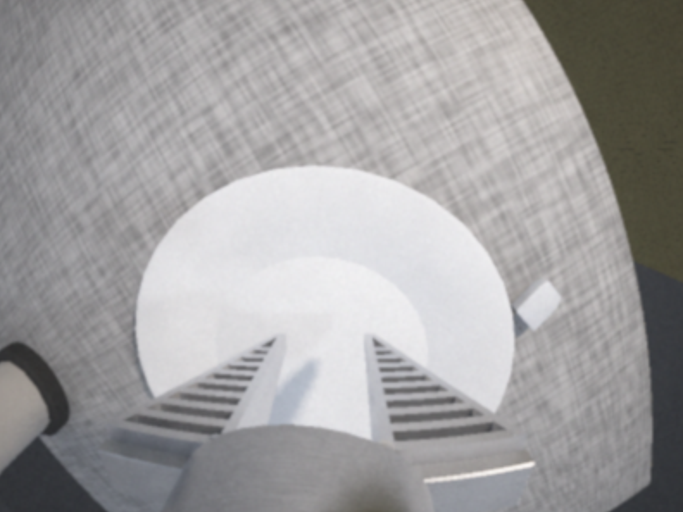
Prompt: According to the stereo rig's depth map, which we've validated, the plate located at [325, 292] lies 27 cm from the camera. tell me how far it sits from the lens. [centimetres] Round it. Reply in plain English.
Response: Measured from the camera, the plate located at [325, 292] is 27 cm away.

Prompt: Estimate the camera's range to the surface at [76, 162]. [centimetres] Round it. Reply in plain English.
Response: The surface at [76, 162] sits 26 cm from the camera.

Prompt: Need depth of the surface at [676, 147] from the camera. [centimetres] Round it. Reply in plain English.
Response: The distance between the lens and the surface at [676, 147] is 49 cm.

